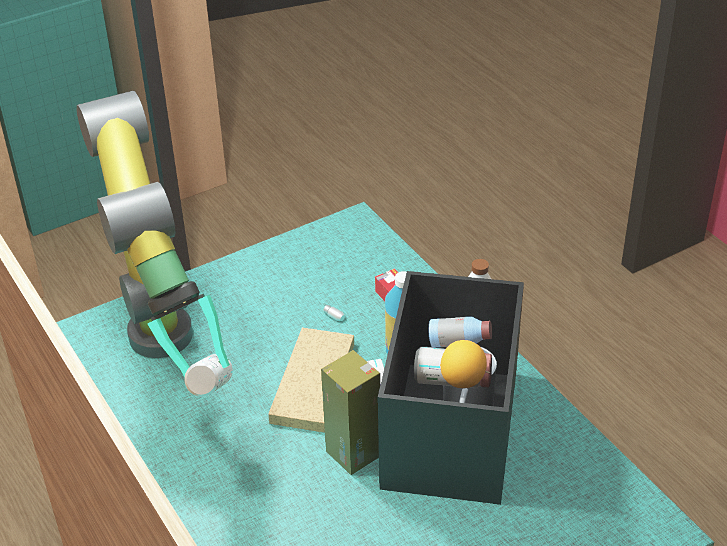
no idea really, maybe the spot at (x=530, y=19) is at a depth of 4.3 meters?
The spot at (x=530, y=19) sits 4.92 meters from the camera.
